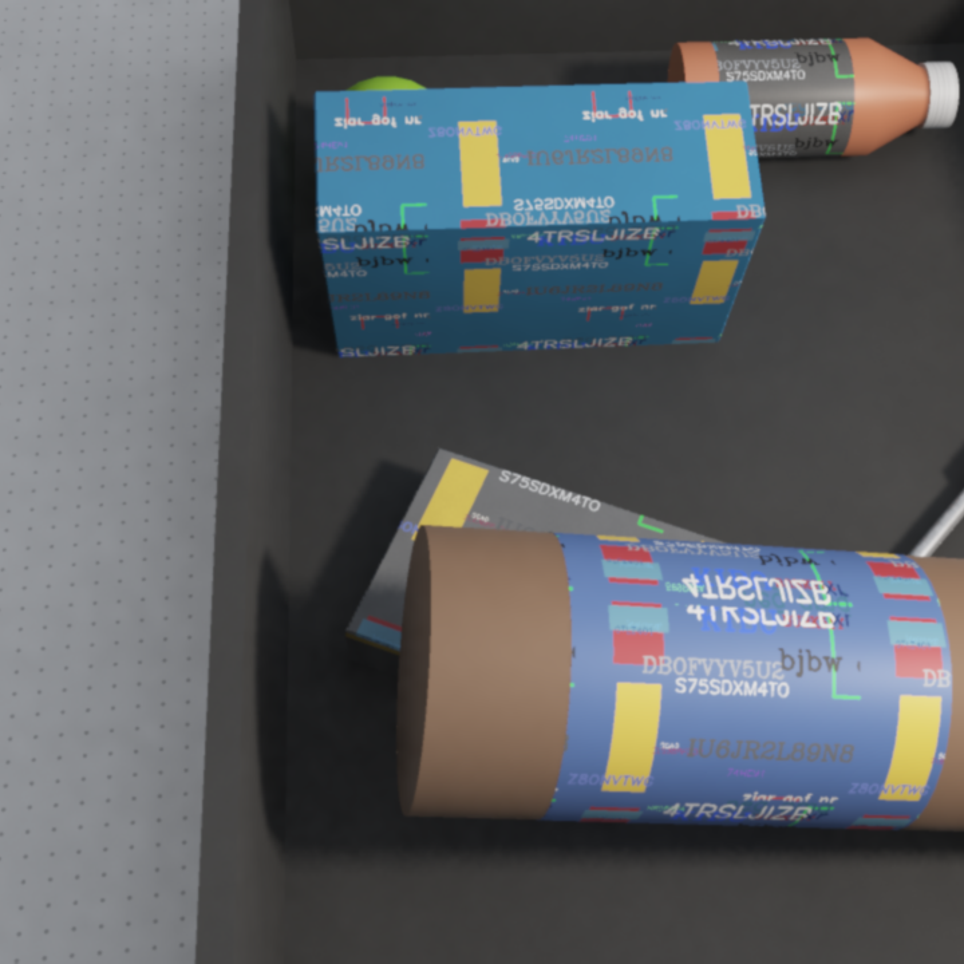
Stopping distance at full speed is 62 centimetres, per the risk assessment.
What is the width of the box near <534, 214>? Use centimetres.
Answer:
16.2
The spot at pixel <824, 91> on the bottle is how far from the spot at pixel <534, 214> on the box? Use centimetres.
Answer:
19.6
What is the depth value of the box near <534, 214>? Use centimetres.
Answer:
55.1
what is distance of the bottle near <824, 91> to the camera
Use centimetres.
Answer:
67.8
